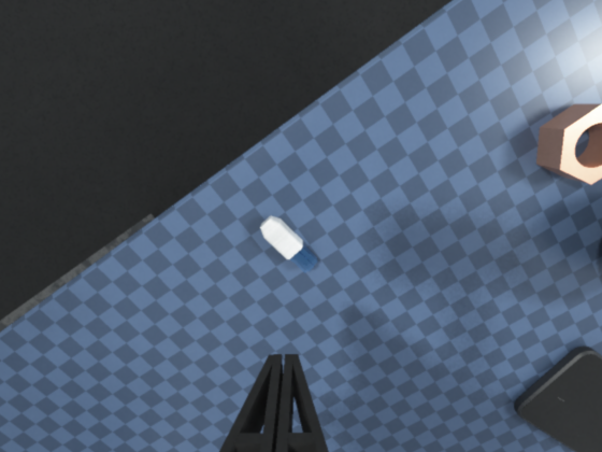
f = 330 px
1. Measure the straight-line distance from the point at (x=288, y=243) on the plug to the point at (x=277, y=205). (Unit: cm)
2.6
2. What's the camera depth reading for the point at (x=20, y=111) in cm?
77.6
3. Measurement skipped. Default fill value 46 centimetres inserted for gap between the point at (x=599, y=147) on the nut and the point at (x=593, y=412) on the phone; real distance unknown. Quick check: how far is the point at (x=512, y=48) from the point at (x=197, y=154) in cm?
73.4
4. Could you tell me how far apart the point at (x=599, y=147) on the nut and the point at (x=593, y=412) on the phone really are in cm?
21.3
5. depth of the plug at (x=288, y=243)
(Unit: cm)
20.7
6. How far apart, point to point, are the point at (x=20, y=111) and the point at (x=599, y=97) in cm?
102.8
